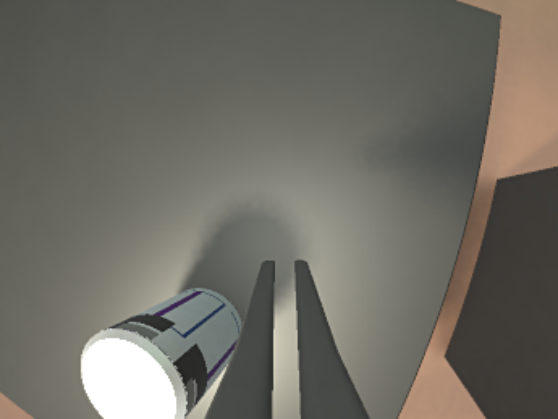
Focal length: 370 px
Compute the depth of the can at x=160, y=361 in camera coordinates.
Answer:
16.6 cm
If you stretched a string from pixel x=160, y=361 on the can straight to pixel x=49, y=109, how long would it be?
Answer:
28.8 cm
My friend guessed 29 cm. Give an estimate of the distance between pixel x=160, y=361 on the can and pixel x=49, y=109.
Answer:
28.8 cm
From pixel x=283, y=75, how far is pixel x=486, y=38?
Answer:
17.3 cm
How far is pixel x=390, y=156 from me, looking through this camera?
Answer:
26.6 cm
